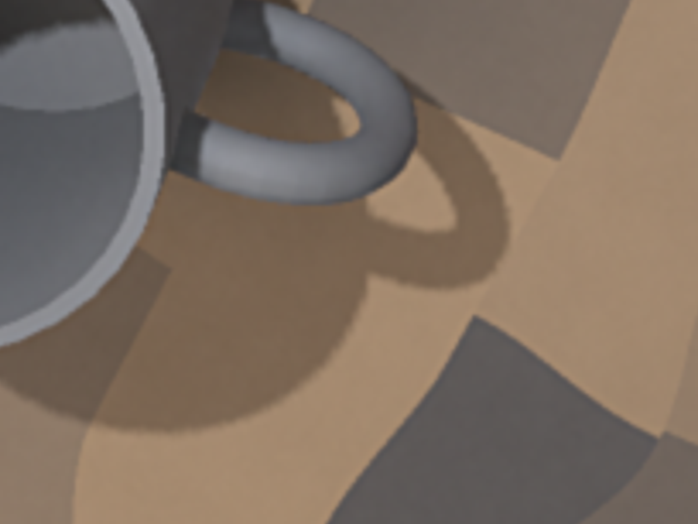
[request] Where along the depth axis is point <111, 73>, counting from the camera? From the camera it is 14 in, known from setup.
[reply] The camera sees point <111, 73> at a depth of 14 in.
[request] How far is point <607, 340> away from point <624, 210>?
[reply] Taking depth into account, point <607, 340> and point <624, 210> are 1.1 in apart.
